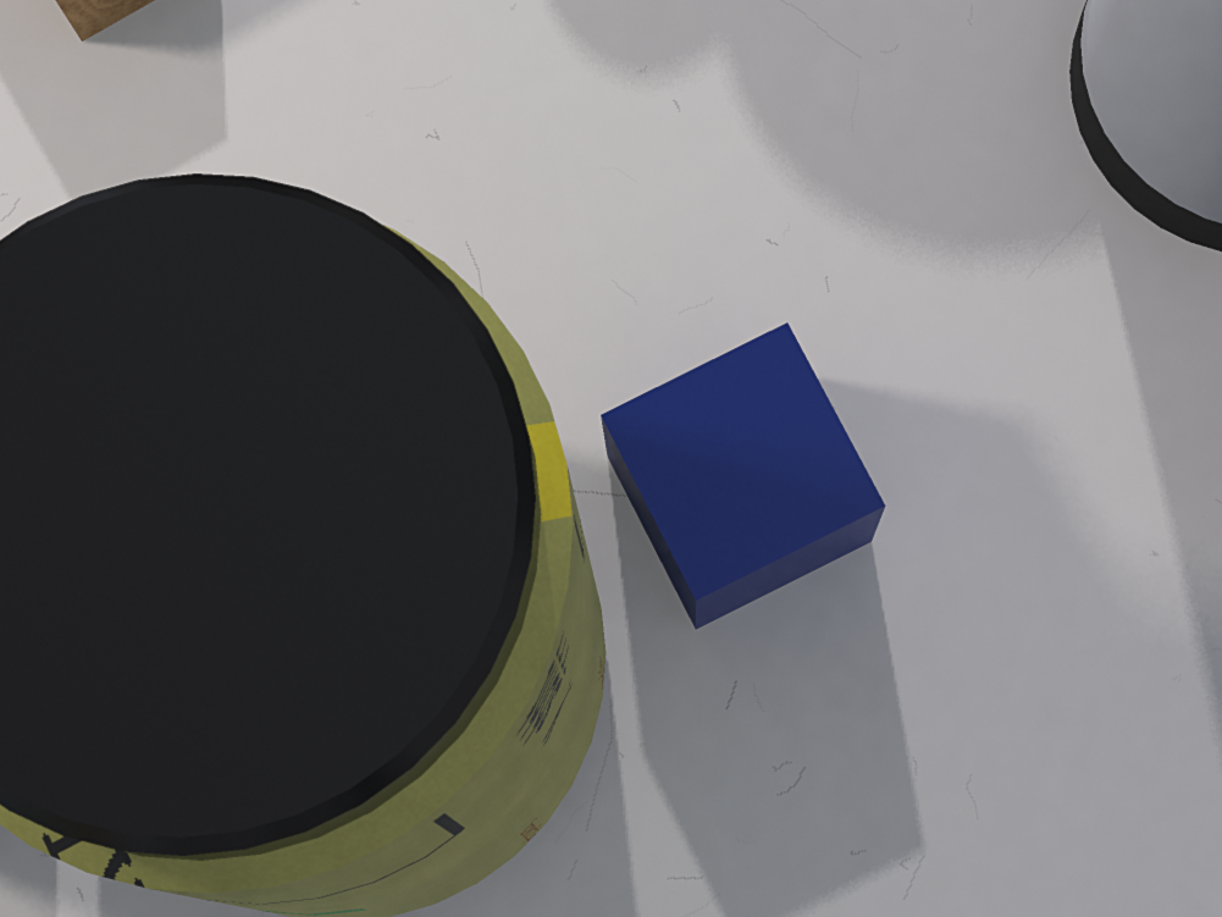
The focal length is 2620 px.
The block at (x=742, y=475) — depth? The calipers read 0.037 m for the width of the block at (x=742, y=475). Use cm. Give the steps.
Physical span = 3.7 cm (given)
Endpoints: (642, 524), (841, 425)
Span in pixels = sqrt((841 - 642)^2 + (524 - 425)^2) = 222 px
Distance = focal length * physical span / span in pixels = 2620 * 3.7 / 222 = 43.7 cm
